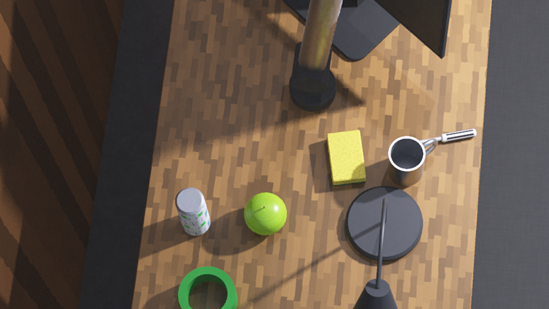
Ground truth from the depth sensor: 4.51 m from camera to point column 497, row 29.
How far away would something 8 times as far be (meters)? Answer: 36.08
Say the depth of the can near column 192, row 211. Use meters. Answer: 3.18
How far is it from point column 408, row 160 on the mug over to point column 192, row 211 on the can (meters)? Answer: 0.49
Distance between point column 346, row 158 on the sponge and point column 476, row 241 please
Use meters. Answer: 1.07
